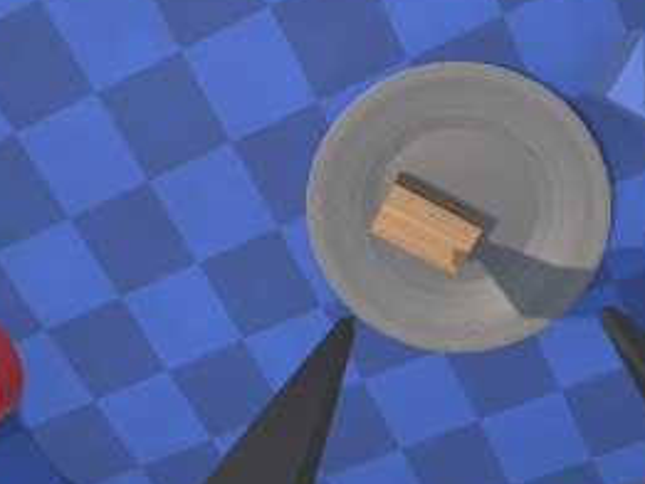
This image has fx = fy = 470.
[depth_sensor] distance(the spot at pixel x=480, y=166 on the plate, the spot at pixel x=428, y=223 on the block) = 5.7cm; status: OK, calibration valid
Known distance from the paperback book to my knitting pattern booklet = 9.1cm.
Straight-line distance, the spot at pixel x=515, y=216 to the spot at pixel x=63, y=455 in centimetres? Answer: 42.8cm
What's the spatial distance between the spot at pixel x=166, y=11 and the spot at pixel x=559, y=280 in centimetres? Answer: I get 32.5cm.
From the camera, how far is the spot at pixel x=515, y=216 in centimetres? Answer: 31.3cm from the camera.
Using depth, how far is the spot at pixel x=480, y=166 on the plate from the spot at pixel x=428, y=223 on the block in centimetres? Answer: 5.7cm
